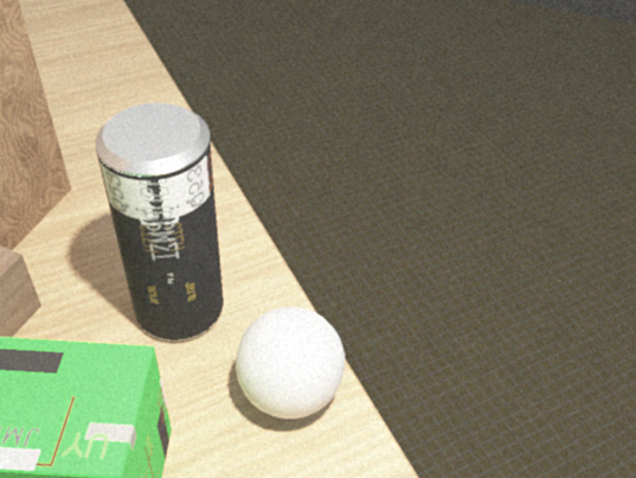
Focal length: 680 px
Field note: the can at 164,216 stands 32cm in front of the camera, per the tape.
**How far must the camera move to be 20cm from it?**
Going by the figure you gave, it's 12cm.

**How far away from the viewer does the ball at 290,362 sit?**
The camera is 32.8cm from the ball at 290,362.

